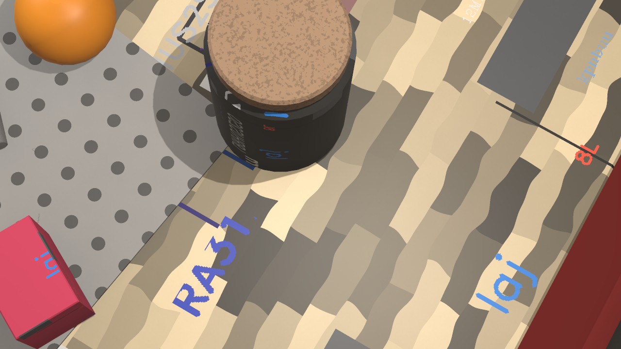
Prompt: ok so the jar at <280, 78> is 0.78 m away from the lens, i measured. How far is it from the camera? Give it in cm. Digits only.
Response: 78

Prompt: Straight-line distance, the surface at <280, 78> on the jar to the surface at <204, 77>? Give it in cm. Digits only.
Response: 20.3

